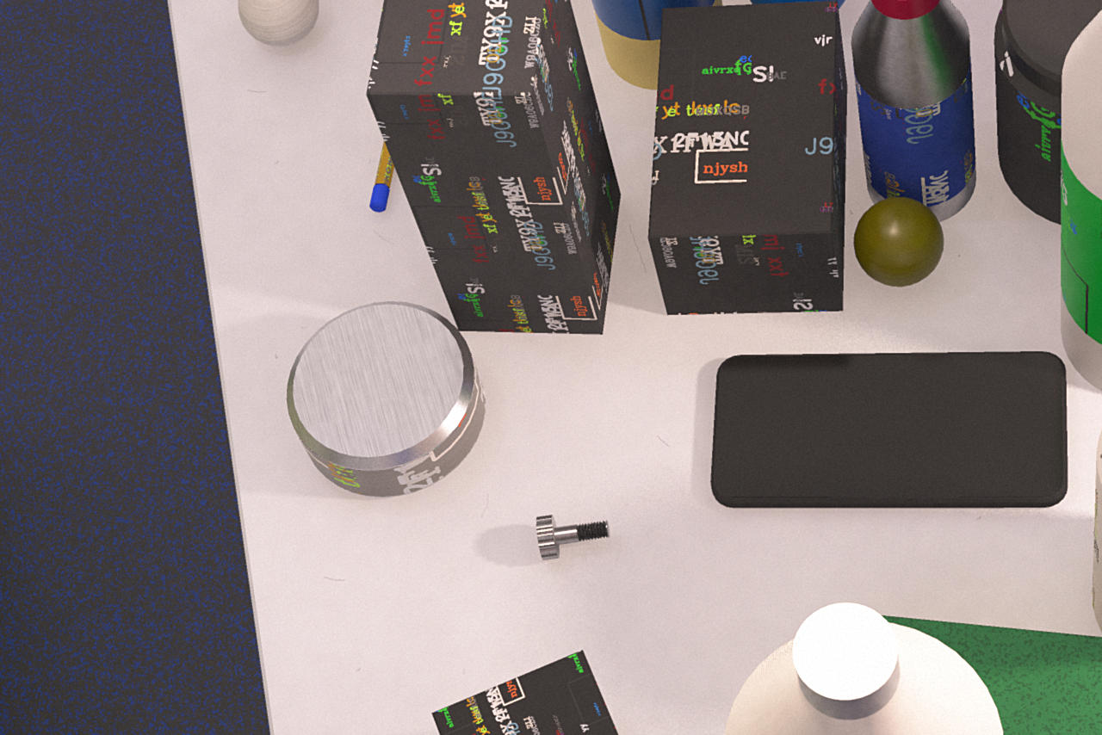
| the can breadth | 84 mm |
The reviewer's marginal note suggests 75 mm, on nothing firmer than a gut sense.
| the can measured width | 84 mm |
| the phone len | 151 mm |
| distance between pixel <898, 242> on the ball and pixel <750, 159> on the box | 74 mm |
